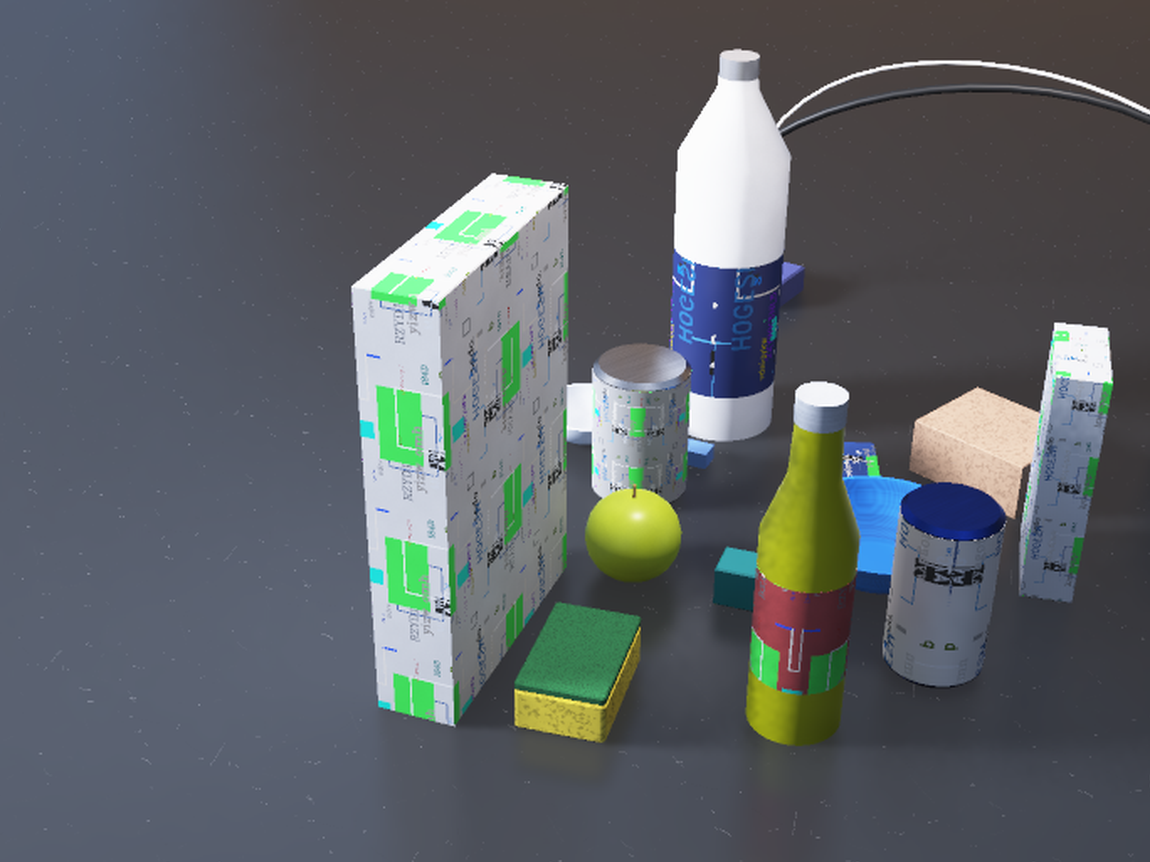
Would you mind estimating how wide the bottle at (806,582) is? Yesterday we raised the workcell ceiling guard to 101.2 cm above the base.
5.9 cm.
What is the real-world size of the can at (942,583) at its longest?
13.4 cm.
